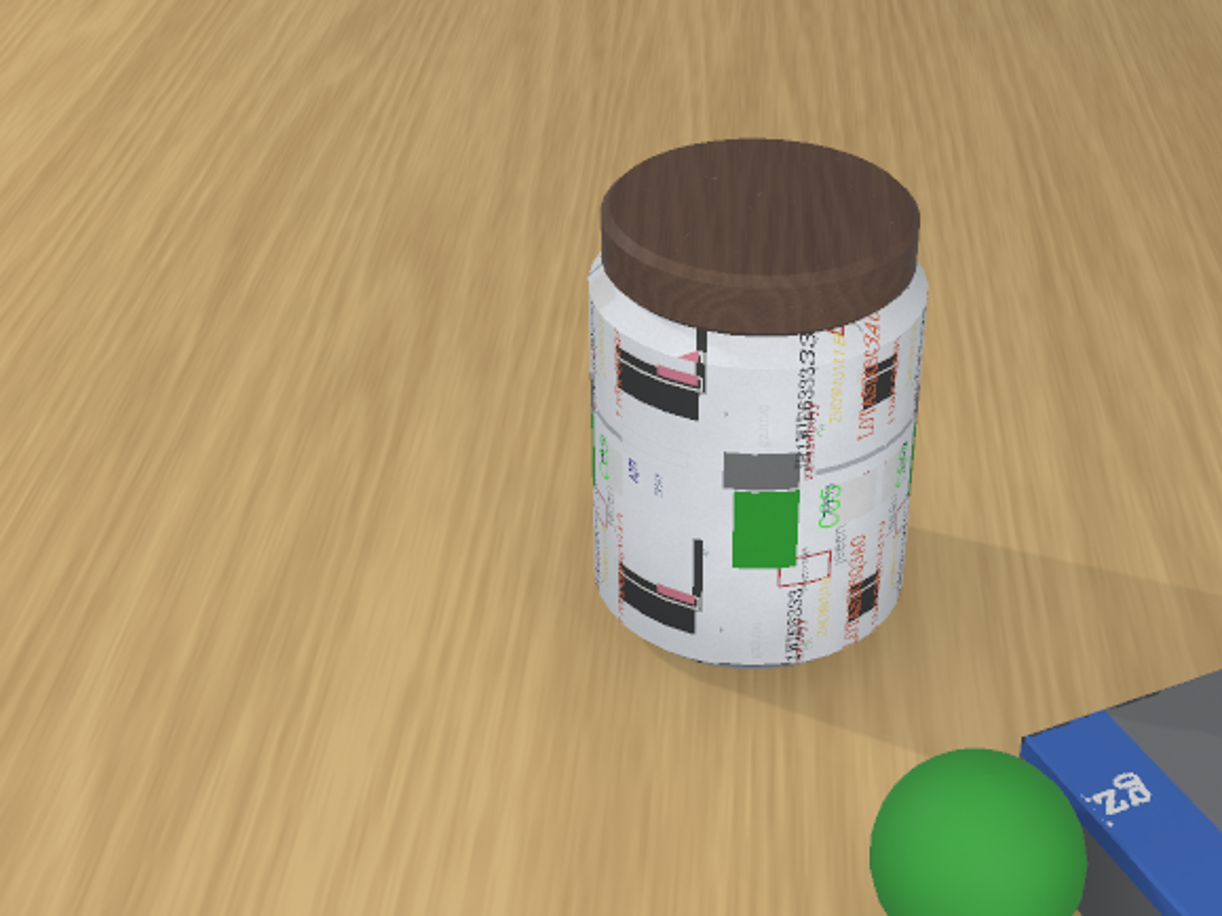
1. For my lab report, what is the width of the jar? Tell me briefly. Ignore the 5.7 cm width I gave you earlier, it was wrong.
Approximately 7.5 cm.
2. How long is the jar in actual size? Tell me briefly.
close to 12.5 cm
